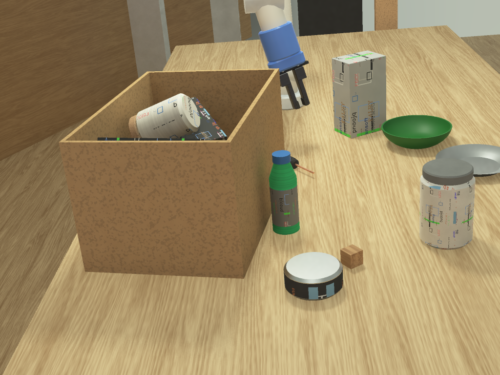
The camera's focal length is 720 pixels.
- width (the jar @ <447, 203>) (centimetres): 7.9
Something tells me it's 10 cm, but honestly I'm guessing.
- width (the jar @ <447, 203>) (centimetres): 7.9
